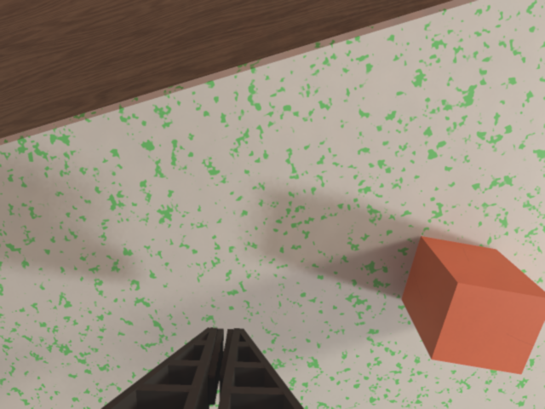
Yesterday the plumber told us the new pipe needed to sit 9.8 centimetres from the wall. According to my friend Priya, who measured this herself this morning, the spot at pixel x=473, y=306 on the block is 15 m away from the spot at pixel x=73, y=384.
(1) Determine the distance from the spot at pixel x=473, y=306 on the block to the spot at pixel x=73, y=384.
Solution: I think there's been a mix-up: it looks like 14.6 centimetres, not 15 m.
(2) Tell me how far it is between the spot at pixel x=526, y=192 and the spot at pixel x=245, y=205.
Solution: approx 9 centimetres
